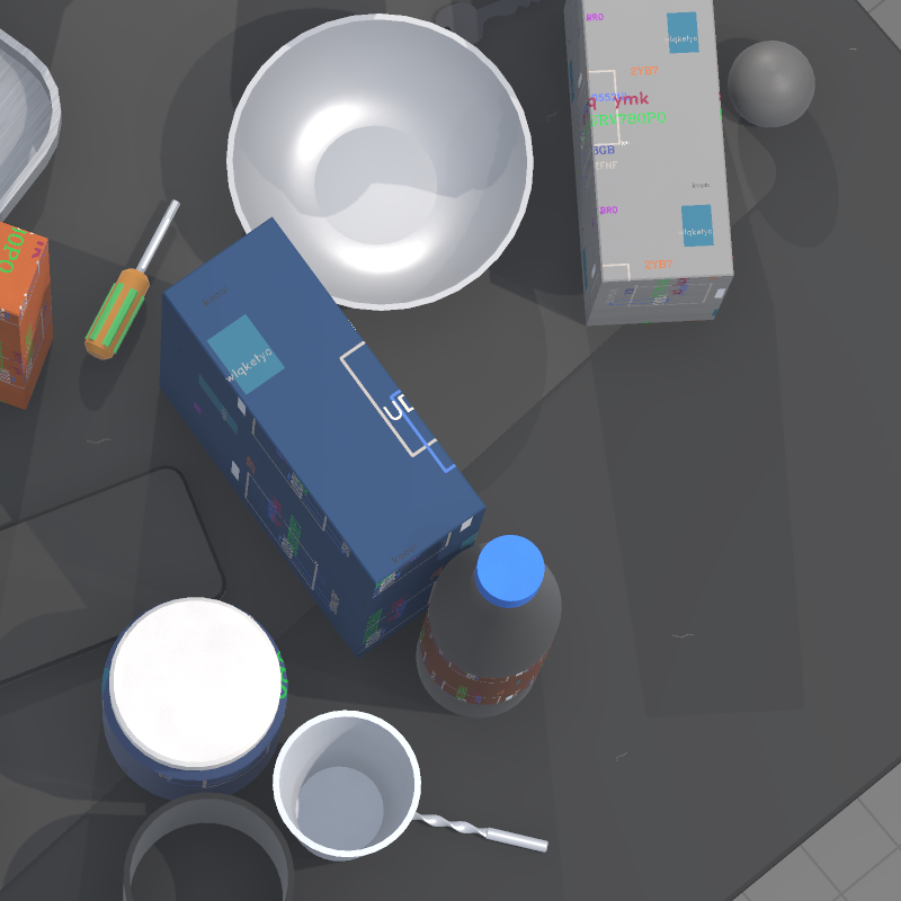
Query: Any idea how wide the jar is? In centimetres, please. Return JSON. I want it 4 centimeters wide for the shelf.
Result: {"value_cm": 9}
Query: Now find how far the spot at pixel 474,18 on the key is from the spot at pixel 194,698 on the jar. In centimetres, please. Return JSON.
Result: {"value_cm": 40}
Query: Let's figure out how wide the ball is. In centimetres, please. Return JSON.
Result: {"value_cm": 4}
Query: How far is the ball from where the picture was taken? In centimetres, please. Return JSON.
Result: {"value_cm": 266}
